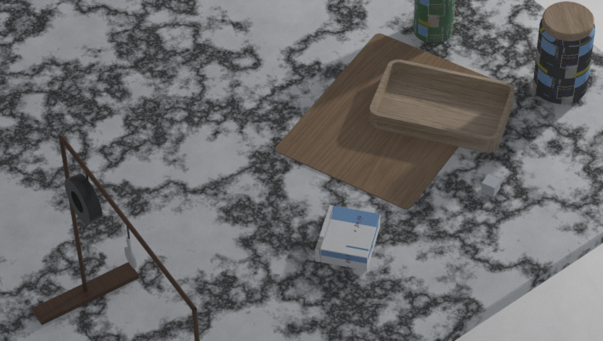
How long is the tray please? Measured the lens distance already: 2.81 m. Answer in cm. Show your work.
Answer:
Distance from the camera ≈ 281.0 cm, as given
Endpoints: (376, 90), (507, 119)
Span in the image = √((507 − 376)² + (119 − 90)²) = 134 px
Focal length ≈ 1780 px
True span = distance from the camera × span in the image ÷ focal length = 281.0 × 134 ÷ 1780 = 21.2 cm
